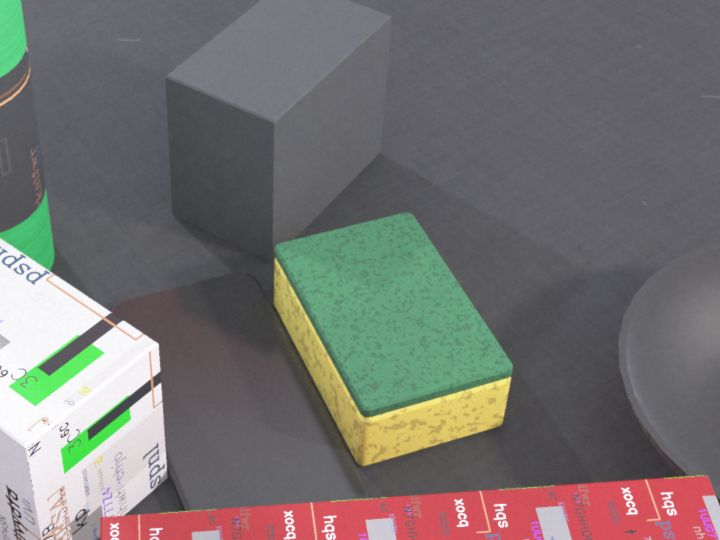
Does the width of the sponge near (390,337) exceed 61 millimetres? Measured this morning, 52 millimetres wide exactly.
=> no
